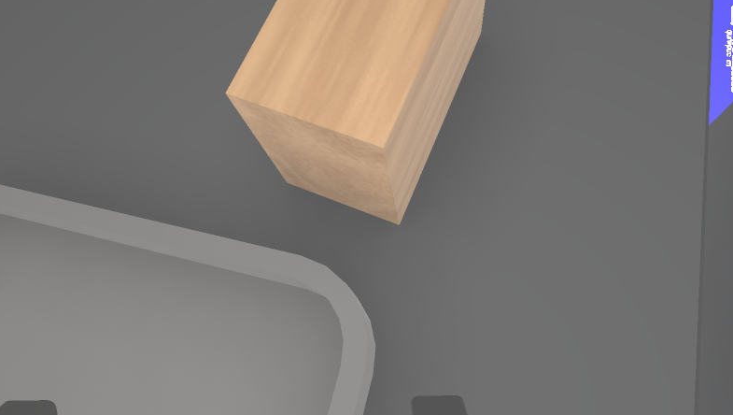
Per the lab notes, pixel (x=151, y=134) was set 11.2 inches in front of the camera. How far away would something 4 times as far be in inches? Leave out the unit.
44.8

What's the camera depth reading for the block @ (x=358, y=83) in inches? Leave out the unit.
7.2

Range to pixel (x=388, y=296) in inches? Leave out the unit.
9.6

